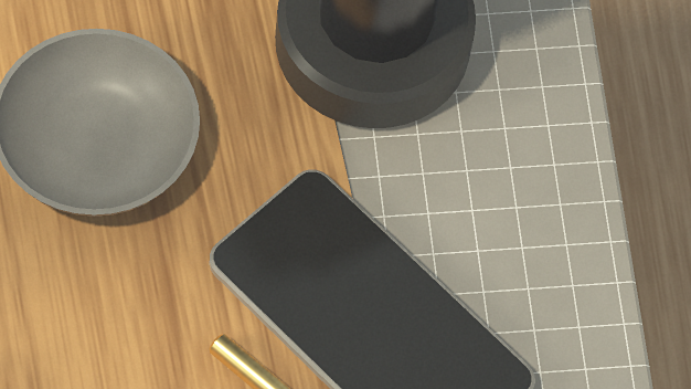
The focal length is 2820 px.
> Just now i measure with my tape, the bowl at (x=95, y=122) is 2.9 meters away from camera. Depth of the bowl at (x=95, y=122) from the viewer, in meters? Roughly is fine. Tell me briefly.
Measured from the camera, the bowl at (x=95, y=122) is 2.9 meters away.
